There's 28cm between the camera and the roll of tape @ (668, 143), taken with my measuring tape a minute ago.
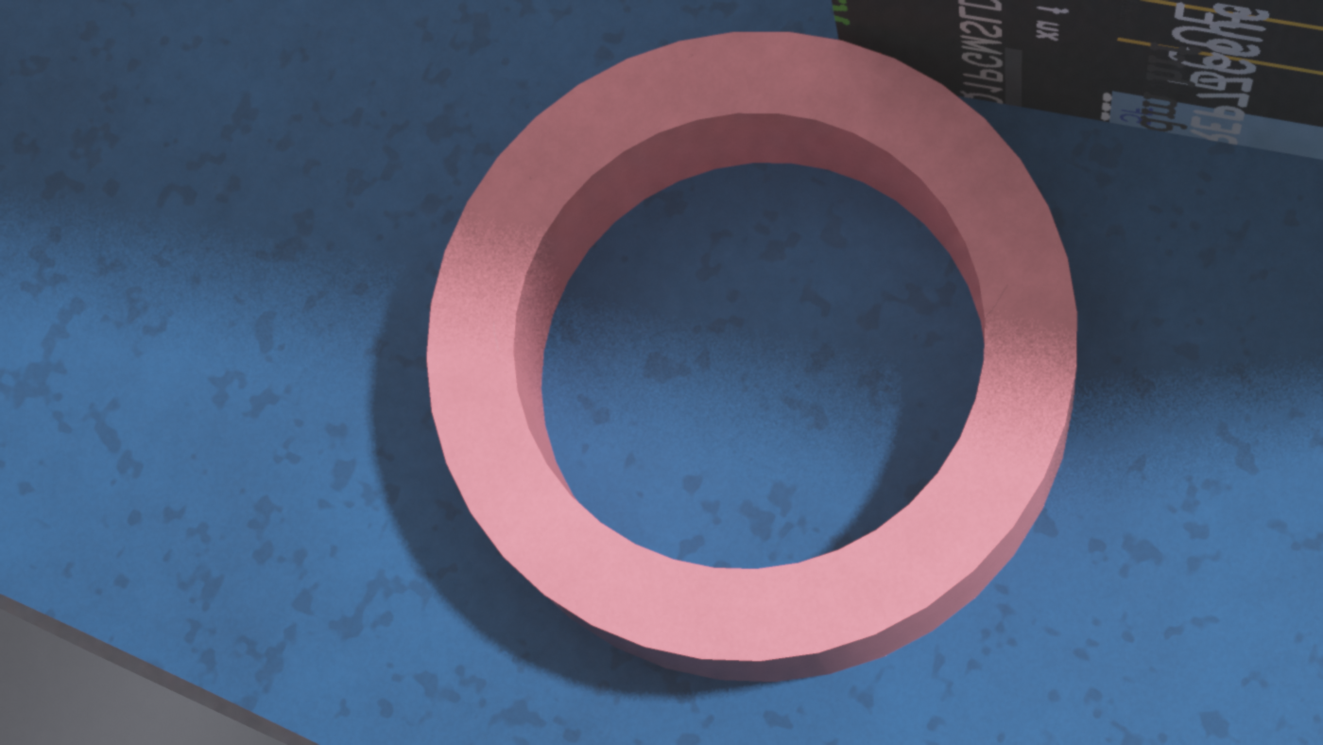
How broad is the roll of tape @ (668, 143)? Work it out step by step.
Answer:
Depth = 28.0 cm (your figure)
Endpoints: (427, 351), (1075, 361)
Size in pixels = √((1075 − 427)² + (361 − 351)²) = 648 px
Focal length ≈ 2430 px
Actual size = depth × size in pixels ÷ focal length = 28.0 × 648 ÷ 2430 = 7.5 cm
